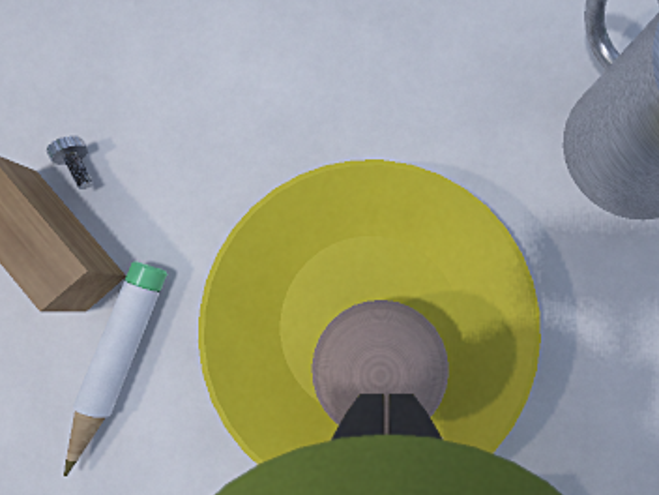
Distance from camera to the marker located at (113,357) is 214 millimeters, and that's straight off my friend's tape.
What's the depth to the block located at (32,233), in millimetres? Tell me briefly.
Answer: The camera is 206 millimeters from the block located at (32,233).
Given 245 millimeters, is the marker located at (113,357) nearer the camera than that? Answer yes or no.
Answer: Yes
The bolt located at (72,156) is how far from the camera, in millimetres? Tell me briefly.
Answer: It's 230 millimeters away.
